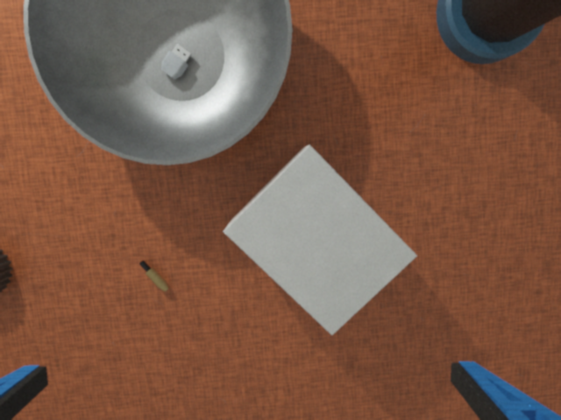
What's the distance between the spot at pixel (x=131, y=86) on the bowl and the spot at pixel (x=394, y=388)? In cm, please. Around 39 cm
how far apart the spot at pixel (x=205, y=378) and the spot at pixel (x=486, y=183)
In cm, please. Around 33.8 cm
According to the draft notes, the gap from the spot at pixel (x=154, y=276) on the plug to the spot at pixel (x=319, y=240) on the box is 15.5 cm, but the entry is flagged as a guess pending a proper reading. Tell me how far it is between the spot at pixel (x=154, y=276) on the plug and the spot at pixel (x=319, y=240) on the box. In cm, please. Around 16.5 cm
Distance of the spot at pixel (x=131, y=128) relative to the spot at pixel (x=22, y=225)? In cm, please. Around 14.8 cm
